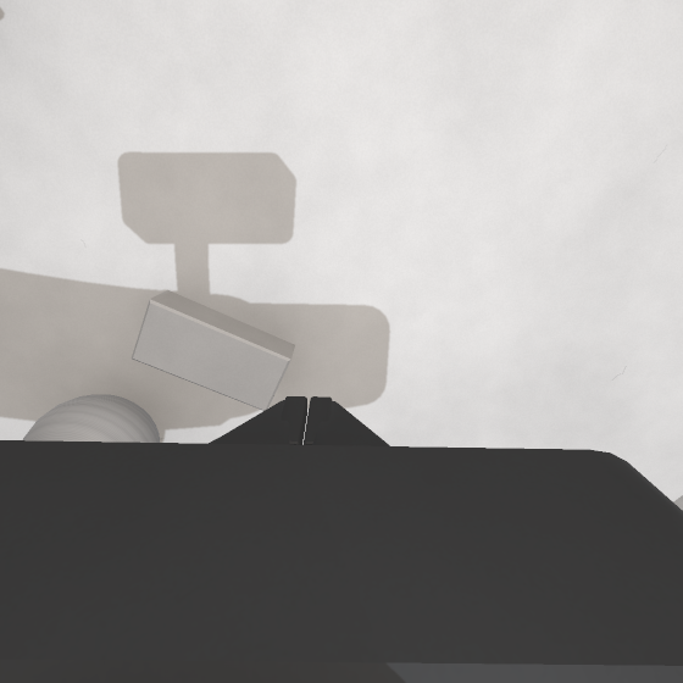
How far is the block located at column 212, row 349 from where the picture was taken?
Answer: 16.9 cm.
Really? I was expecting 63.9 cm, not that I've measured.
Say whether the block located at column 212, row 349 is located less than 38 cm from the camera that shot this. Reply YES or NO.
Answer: YES.
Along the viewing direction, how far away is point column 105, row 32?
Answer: 14.4 cm.
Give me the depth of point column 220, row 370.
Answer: 17.2 cm.
